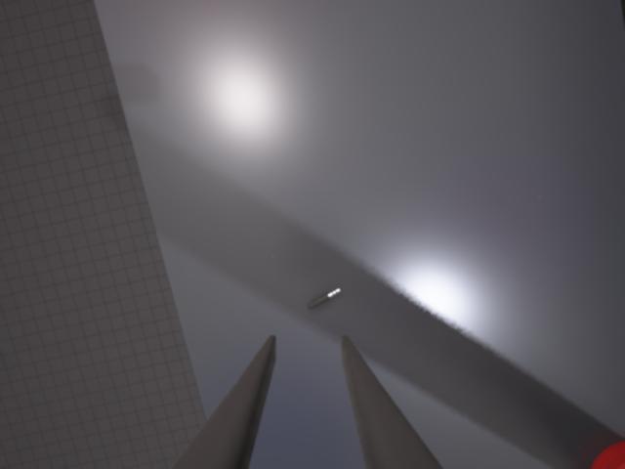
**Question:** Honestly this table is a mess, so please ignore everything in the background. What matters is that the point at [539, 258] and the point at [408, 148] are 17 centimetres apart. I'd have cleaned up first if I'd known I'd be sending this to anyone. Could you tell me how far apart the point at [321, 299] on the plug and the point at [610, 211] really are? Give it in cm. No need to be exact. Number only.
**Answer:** 29

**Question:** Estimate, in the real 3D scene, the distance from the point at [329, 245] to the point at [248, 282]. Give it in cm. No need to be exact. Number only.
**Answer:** 9

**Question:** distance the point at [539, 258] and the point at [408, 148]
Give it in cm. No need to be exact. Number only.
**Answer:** 17

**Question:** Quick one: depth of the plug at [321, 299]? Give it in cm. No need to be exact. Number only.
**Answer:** 27

